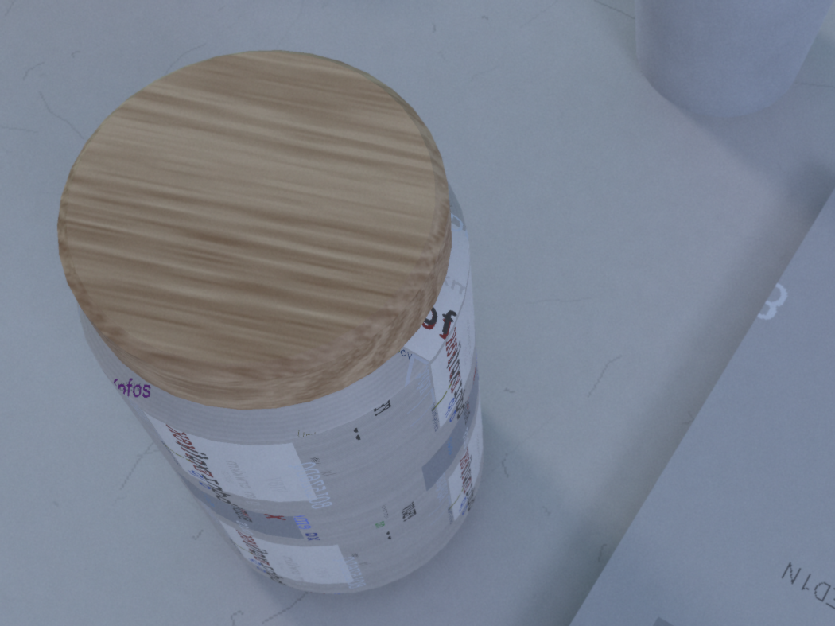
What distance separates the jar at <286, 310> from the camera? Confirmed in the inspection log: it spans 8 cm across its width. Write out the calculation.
Real size = 8.0 cm (from the question)
Opposite edges: (111, 382), (470, 264)
Size in pixels = √((470 − 111)² + (382 − 264)²) = 378 px
Focal length ≈ 1270 px
Depth = focal length × real size / size in pixels = 1270 × 8.0 / 378 = 26.9 cm
